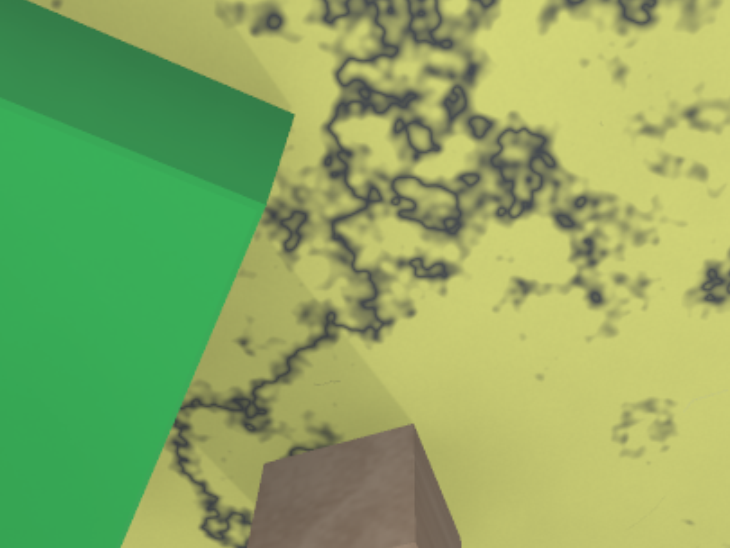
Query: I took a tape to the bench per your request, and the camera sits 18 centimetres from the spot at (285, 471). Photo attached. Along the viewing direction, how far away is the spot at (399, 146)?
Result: 15.2 centimetres
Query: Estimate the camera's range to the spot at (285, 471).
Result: 18 centimetres
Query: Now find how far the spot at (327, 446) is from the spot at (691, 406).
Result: 7 centimetres
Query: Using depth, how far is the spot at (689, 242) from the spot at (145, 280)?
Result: 9.2 centimetres
